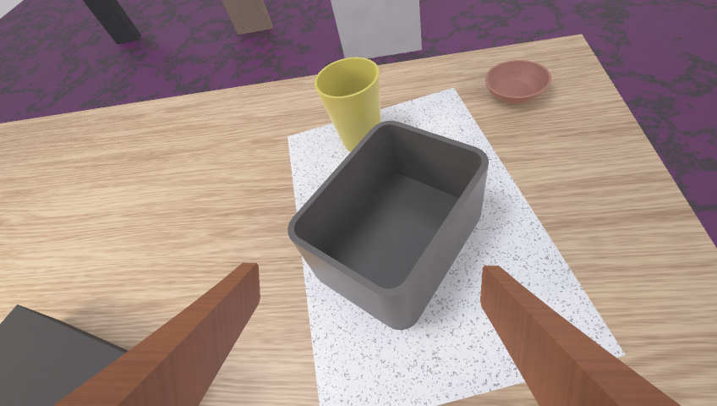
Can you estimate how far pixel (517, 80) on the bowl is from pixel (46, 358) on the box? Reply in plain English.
I'd say 24.3 inches.
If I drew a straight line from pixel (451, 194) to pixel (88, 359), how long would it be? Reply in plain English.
Roughly 15.2 inches.
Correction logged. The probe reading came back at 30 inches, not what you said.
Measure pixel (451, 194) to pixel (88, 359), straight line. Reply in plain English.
30 inches
